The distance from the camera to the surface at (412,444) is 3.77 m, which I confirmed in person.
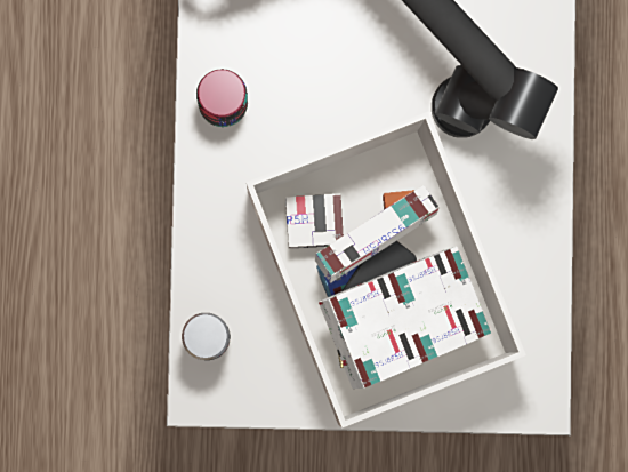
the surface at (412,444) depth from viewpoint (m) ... 3.77
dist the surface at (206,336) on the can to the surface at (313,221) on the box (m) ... 0.26
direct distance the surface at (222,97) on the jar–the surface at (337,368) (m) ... 0.47
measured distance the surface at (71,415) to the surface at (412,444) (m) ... 0.68
